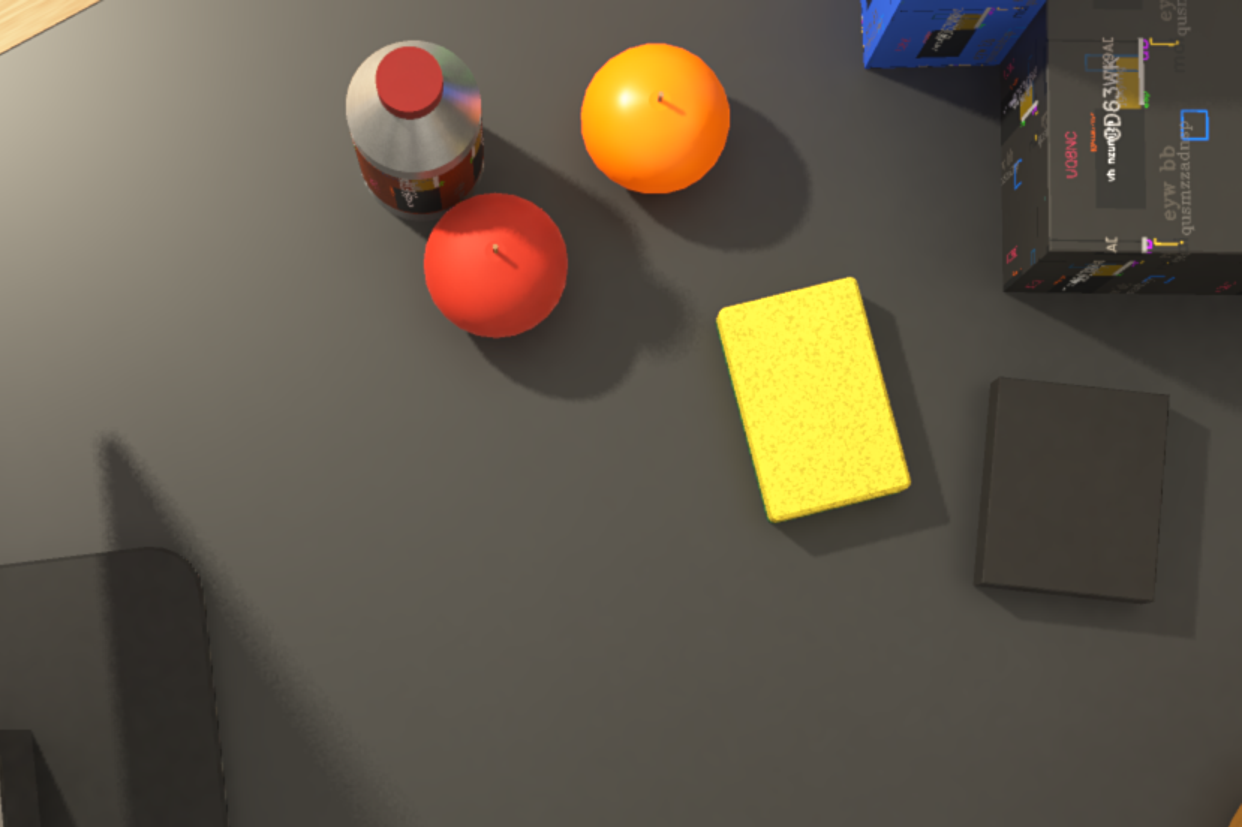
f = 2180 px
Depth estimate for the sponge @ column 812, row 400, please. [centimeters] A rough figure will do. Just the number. 107
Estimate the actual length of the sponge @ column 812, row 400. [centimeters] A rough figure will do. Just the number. 11
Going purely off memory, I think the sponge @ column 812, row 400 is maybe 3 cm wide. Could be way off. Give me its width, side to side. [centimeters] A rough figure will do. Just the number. 7
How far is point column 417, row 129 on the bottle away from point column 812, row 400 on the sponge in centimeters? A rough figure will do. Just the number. 24
